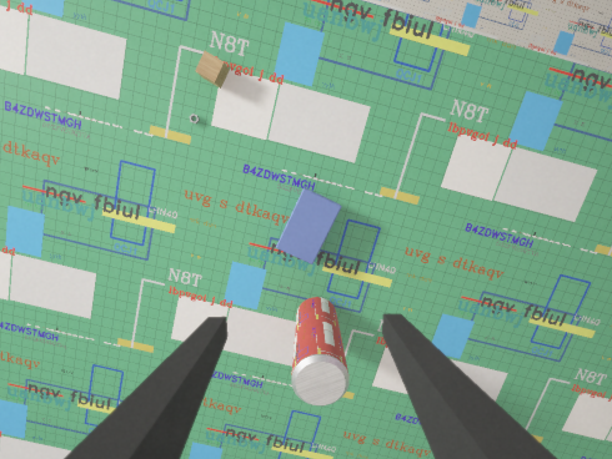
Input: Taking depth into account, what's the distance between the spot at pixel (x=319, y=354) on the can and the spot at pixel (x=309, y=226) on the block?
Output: 141 mm
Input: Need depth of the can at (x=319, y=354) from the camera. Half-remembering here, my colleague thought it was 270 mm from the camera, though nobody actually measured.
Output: 260 mm
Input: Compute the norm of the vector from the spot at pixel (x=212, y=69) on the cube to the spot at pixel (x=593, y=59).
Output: 1382 mm
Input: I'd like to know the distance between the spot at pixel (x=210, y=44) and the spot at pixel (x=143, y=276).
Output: 298 mm
